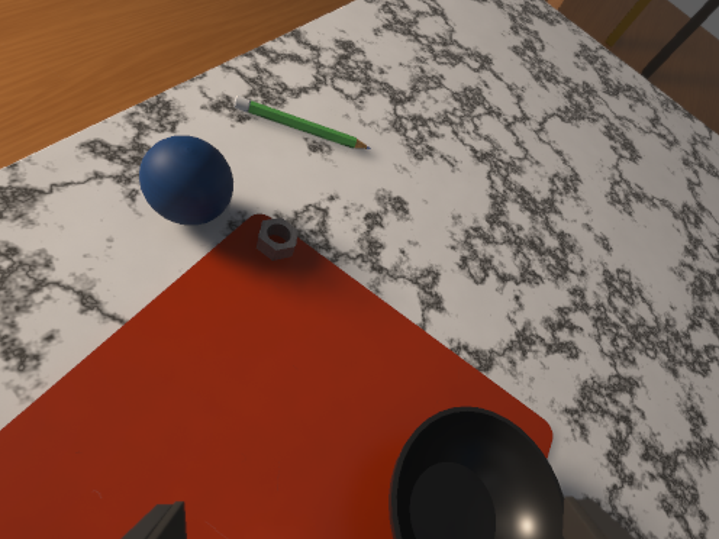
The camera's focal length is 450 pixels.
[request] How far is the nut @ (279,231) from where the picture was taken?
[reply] 13.2 in.
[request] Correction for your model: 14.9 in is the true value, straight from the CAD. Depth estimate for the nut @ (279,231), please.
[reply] 14.9 in.
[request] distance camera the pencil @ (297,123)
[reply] 17.9 in.
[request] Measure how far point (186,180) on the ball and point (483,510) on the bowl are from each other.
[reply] 12.2 in.
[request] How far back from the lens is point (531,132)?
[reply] 24.3 in.
